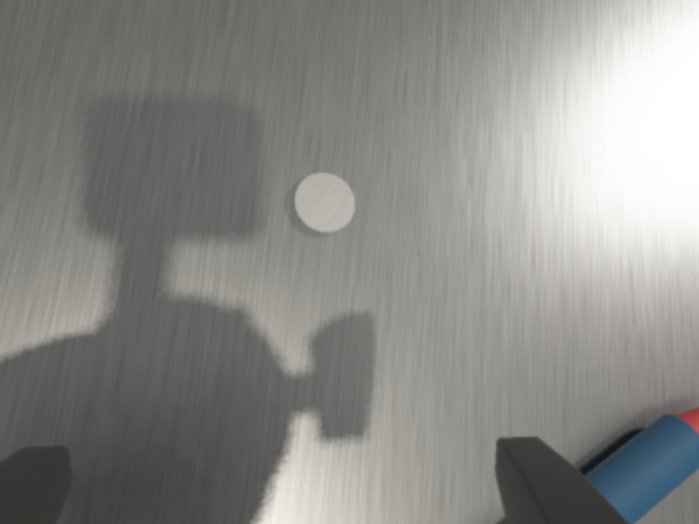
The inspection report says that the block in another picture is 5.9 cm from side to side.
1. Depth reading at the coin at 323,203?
20.6 cm
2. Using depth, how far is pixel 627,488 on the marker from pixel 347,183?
12.7 cm
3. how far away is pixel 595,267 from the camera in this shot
23.3 cm
